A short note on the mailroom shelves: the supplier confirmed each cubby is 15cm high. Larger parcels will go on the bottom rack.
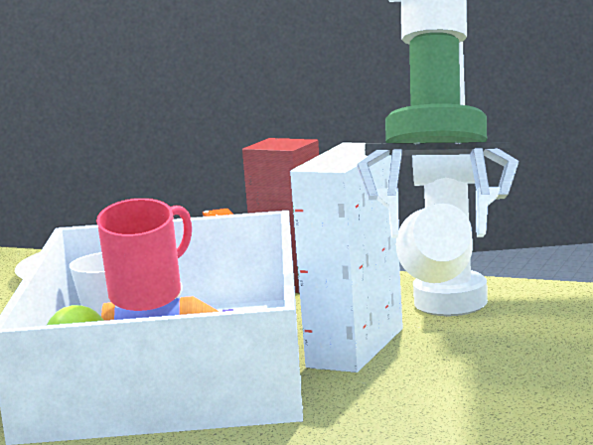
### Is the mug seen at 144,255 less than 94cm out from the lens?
no

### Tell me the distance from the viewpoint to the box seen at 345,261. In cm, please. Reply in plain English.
134.8cm.

